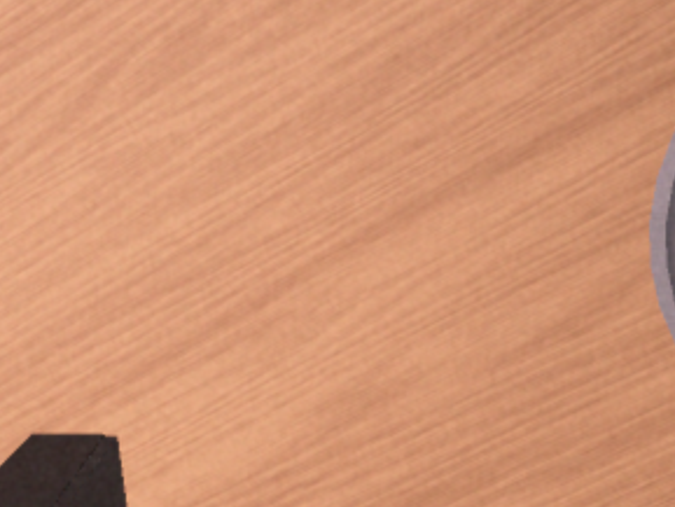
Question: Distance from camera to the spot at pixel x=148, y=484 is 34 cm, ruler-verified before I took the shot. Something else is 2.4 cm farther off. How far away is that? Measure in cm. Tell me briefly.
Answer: It works out to 36.4 cm.

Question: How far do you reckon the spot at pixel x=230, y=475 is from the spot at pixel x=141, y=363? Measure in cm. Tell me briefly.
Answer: 3.7 cm

